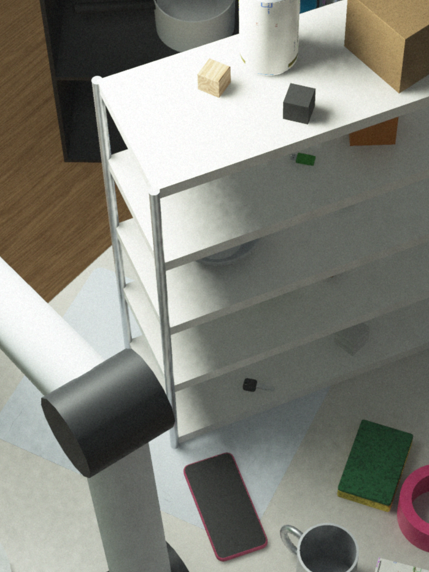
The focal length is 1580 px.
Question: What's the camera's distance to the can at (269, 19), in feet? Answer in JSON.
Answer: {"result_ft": 5.5}

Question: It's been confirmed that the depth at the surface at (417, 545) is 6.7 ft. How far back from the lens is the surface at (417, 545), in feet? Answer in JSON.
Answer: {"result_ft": 6.7}

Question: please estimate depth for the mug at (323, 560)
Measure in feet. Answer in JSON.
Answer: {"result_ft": 6.7}

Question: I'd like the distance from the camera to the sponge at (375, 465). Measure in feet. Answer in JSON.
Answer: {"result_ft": 6.8}

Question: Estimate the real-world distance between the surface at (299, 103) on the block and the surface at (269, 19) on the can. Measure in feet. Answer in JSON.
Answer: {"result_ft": 0.3}

